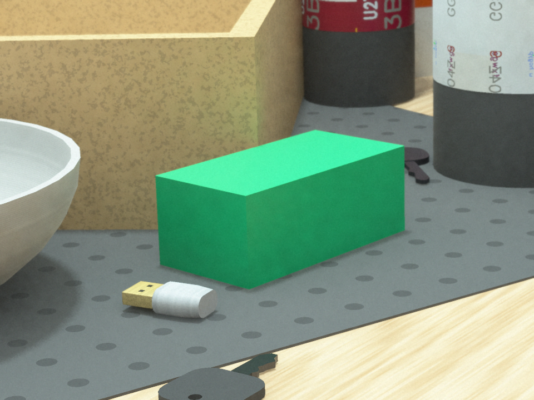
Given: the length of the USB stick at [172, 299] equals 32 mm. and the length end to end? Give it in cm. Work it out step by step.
Real size = 3.2 cm (given)
There's nothing to calculate: the length is 3.2 cm.
